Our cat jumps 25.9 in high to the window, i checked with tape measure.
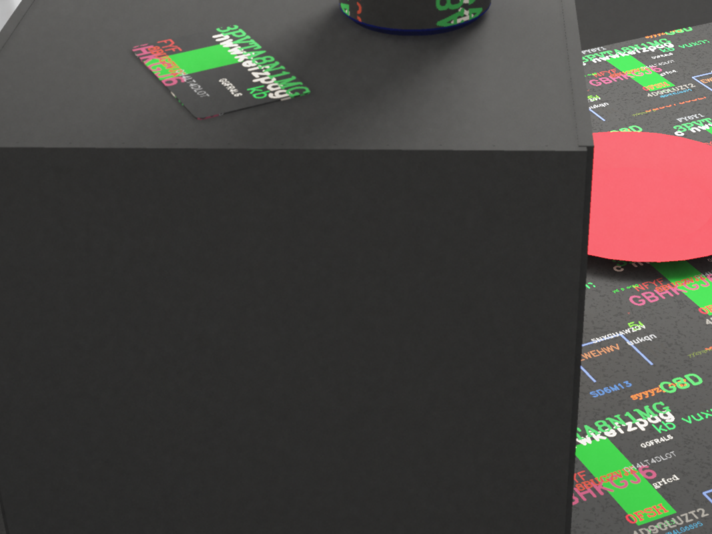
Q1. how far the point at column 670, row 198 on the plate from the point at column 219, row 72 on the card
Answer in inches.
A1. ~24.5 in

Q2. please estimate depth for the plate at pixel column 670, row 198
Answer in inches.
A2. ~47.2 in

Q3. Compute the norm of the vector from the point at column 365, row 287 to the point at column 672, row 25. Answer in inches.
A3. ~101.8 in

